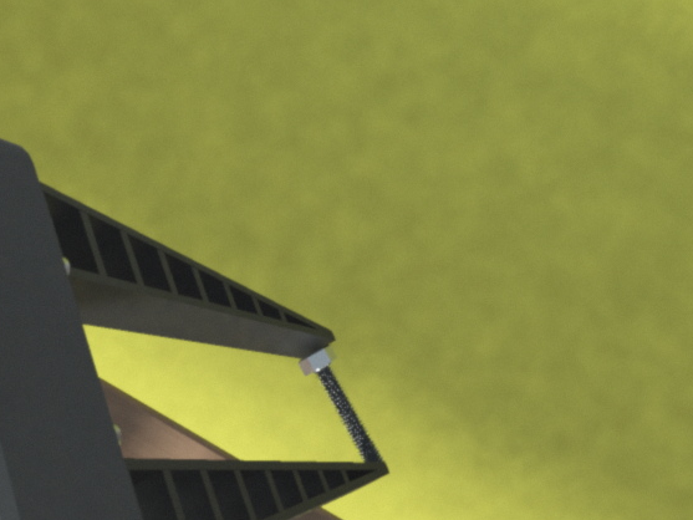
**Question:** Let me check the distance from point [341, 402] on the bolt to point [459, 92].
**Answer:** 133.2 cm

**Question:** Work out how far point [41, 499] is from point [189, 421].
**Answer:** 138.1 cm

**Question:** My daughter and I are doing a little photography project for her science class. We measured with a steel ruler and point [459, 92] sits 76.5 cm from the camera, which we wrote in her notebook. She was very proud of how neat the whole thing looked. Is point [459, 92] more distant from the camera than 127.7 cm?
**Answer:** Nope

